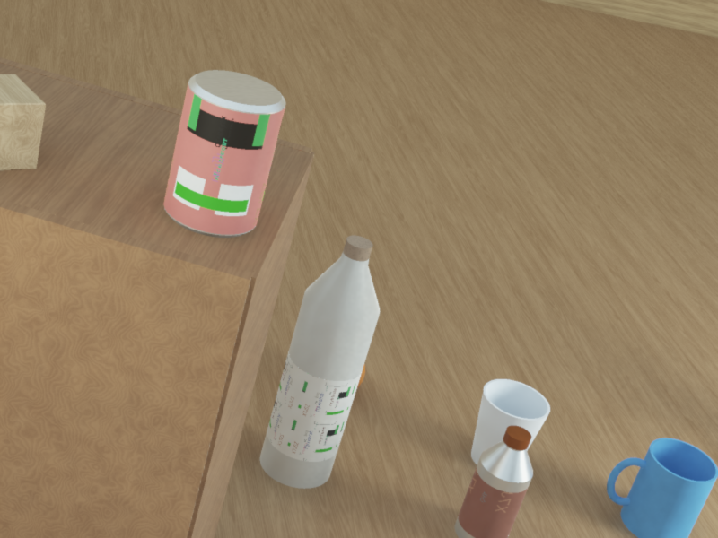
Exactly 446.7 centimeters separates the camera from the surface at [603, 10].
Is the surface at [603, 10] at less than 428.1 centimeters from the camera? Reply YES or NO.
NO

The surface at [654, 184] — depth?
295.2 centimeters

